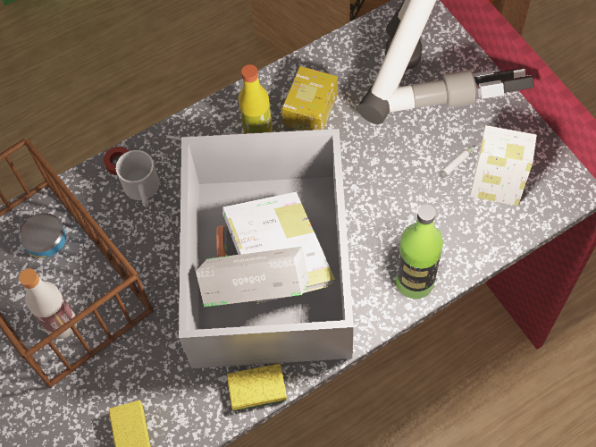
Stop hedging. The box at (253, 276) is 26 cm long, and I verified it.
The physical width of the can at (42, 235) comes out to 11 cm.
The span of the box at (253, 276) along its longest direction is 26 cm.
